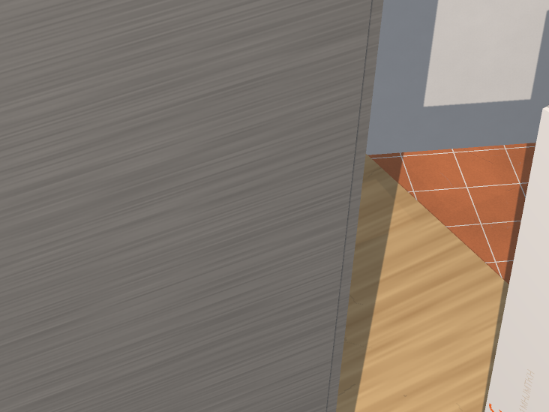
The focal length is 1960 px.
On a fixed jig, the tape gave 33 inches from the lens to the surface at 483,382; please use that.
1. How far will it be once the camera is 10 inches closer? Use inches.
23 inches
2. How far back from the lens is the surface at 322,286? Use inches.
about 22.9 inches
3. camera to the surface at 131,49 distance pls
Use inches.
about 19 inches
